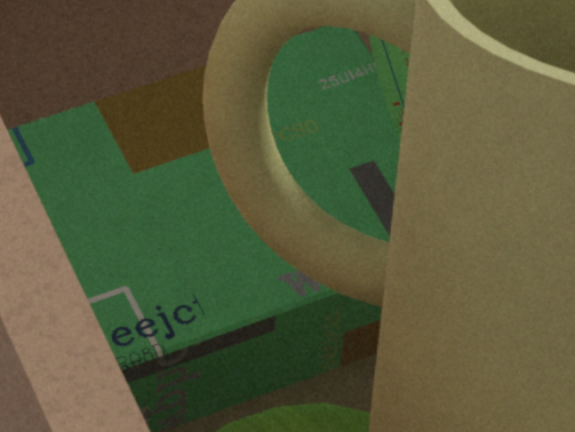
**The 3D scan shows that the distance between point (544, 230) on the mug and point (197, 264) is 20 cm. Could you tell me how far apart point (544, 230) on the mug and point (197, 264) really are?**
20 cm

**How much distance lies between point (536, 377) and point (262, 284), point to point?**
18.3 cm

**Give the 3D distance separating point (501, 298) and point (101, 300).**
19 cm

